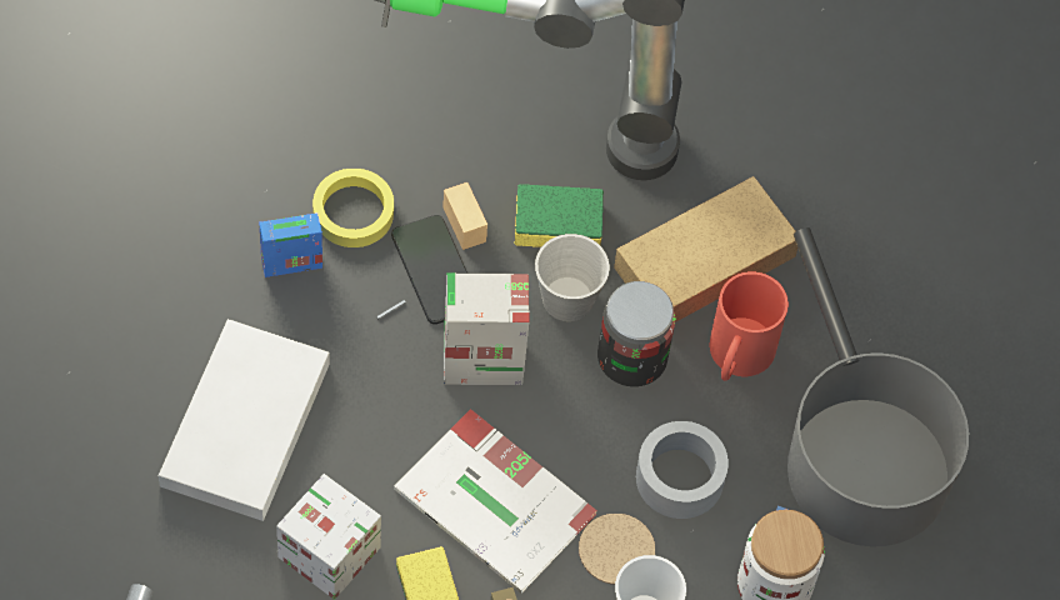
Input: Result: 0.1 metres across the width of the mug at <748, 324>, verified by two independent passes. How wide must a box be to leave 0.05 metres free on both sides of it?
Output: 0.2 metres.
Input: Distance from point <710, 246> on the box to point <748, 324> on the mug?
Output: Approximately 0.13 metres.
